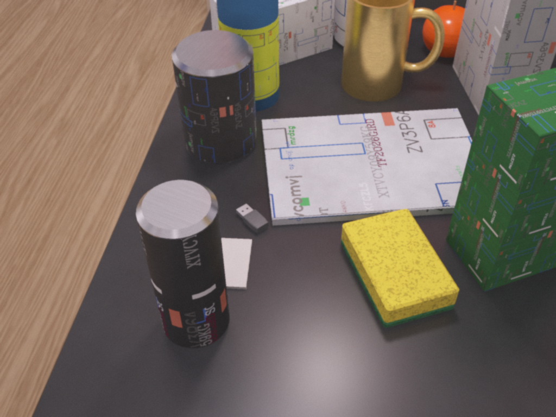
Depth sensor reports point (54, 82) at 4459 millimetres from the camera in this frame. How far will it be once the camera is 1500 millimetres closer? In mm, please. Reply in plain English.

That comes to 2959 millimetres.

